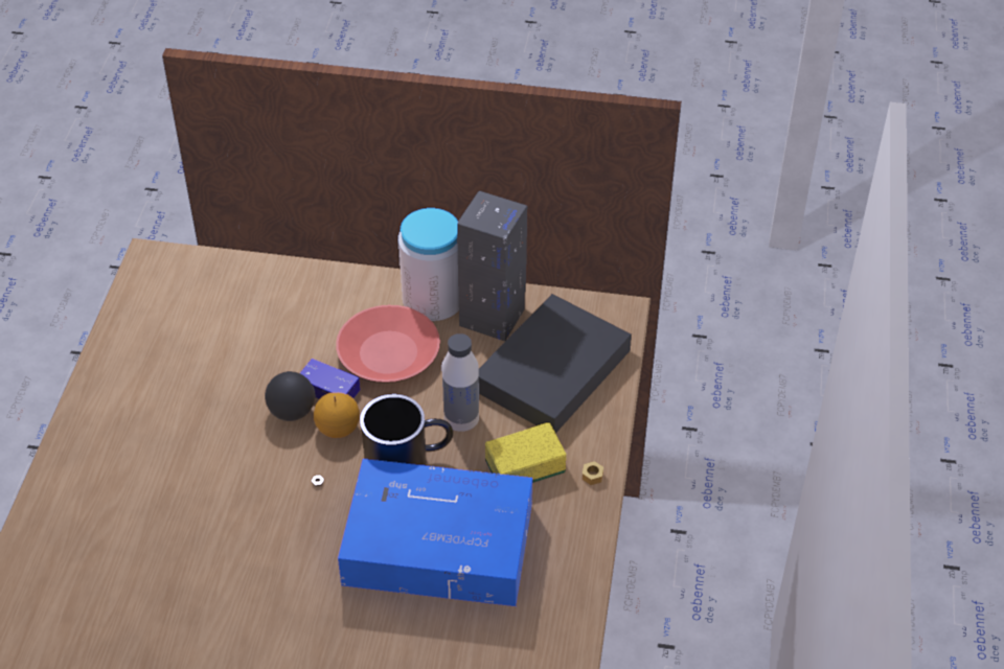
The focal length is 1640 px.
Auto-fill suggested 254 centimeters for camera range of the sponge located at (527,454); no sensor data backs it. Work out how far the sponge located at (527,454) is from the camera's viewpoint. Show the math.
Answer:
True size ~ 6.8 cm
Edge pixels: (518, 432), (533, 482)
Size in pixels = sqrt((533 - 518)**2 + (482 - 432)**2) = 52 px
Distance = focal length * true size / size in pixels = 1640 * 6.8 / 52 = 214.5 cm
